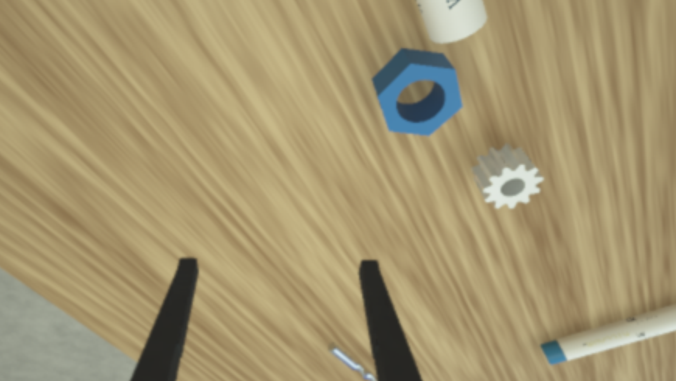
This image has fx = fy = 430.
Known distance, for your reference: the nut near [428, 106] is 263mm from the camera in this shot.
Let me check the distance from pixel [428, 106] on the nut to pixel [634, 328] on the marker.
319mm

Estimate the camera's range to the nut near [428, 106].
263mm

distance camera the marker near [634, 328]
433mm

